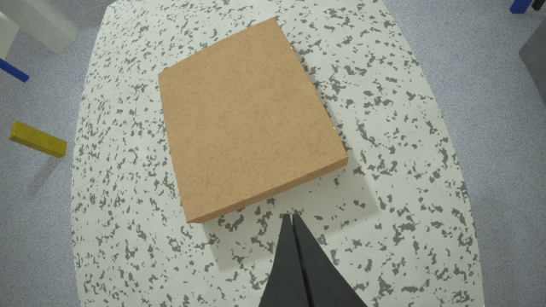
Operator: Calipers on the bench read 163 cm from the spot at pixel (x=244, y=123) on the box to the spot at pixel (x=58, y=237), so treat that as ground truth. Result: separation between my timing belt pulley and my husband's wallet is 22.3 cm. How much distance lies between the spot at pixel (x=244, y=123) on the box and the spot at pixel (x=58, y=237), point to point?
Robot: 163 cm.
